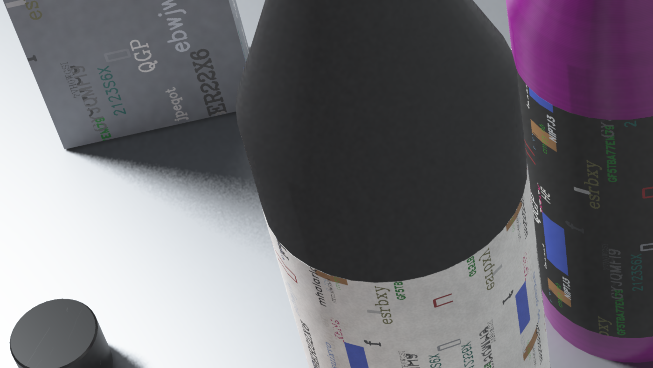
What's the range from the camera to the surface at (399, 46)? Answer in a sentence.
Measured from the camera, the surface at (399, 46) is 41.8 cm away.

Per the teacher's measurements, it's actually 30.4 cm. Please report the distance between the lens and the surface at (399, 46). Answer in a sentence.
The distance from the camera to the surface at (399, 46) is 30.4 cm.

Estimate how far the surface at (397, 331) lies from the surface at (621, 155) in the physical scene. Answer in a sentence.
The surface at (621, 155) and the surface at (397, 331) are 7.3 cm apart.

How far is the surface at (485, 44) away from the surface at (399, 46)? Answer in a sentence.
The 3D distance between the surface at (485, 44) and the surface at (399, 46) comes to 2.3 cm.

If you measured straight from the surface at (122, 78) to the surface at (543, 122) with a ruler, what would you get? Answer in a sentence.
The vector from the surface at (122, 78) to the surface at (543, 122) has a length of 16.4 cm.

